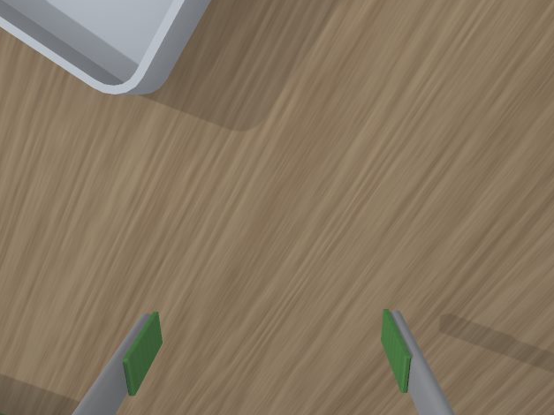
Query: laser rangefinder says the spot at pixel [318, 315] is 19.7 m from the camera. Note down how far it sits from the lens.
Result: Roughly 19.7 centimetres. The 19.7 m figure must have the wrong number or unit.
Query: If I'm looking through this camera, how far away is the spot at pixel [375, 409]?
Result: about 21.9 centimetres
